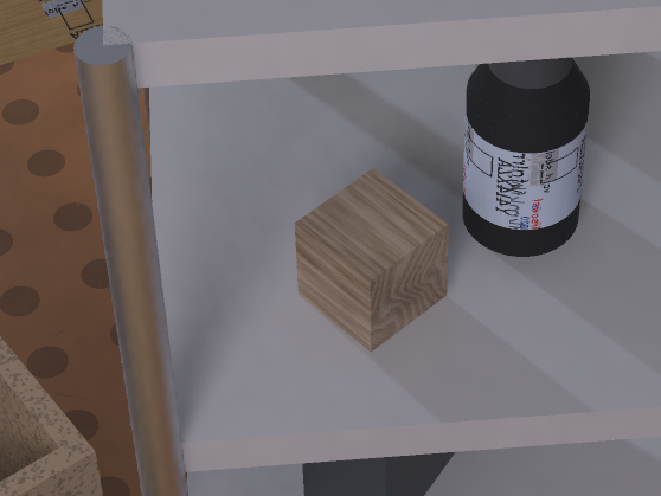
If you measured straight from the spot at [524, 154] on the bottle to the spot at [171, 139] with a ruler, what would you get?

About 6.2 inches.

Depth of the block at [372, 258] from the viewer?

About 28.8 inches.

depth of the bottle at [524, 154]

About 29.2 inches.

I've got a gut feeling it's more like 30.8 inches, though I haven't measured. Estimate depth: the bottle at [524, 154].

About 29.2 inches.

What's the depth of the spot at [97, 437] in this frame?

About 38.8 inches.

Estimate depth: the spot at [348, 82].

About 33.4 inches.

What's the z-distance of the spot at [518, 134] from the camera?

About 28.9 inches.

